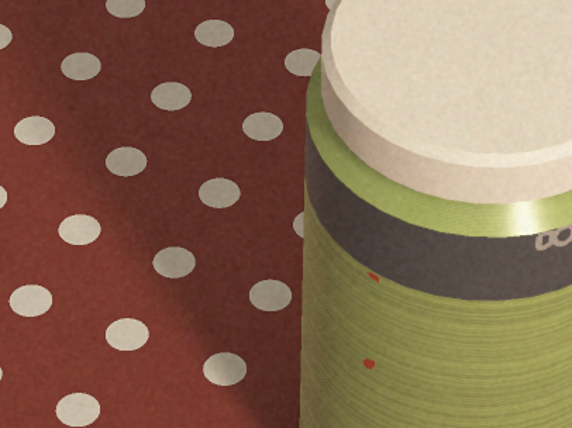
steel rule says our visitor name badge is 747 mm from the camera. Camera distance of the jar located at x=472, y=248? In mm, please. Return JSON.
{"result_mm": 706}
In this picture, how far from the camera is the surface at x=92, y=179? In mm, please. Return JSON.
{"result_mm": 883}
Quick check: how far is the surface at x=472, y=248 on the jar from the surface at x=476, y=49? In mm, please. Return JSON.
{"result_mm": 43}
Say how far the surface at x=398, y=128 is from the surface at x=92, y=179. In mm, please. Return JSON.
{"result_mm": 201}
